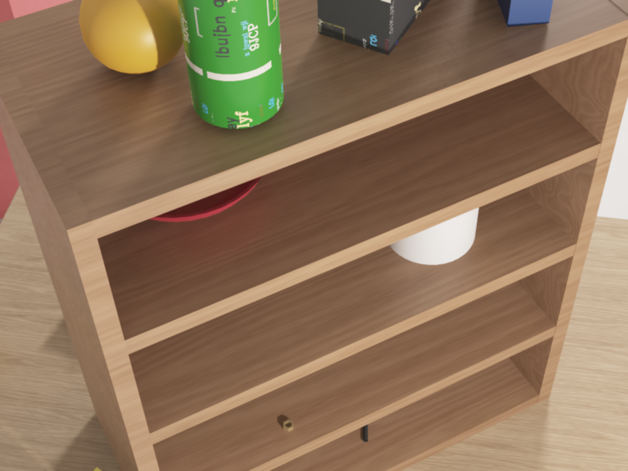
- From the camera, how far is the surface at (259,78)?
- 710 mm
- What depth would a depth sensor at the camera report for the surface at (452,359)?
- 1093 mm
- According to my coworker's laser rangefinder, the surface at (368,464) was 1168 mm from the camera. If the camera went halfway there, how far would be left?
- 584 mm
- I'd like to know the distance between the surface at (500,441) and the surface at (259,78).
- 649 mm
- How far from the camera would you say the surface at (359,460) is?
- 1172 mm
